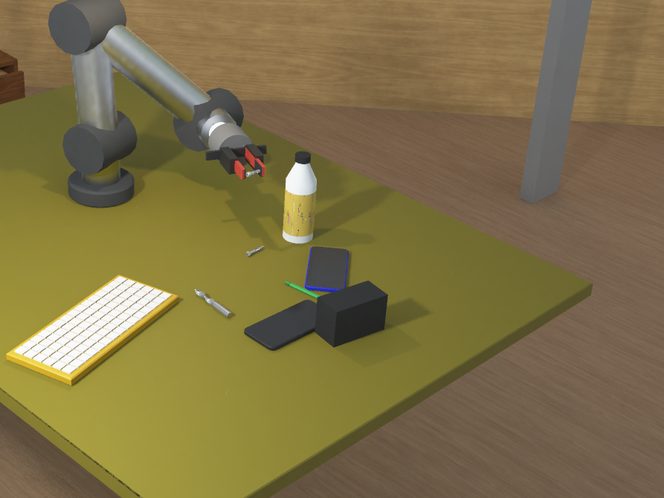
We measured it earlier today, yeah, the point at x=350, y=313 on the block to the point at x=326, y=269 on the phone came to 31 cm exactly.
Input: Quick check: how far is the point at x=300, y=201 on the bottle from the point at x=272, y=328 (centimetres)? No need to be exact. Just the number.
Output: 43
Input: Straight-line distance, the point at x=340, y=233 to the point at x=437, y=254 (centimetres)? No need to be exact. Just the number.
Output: 26
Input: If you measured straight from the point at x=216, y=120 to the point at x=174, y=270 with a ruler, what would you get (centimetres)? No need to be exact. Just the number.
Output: 46
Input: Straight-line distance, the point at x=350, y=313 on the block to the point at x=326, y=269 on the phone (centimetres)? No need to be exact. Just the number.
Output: 31
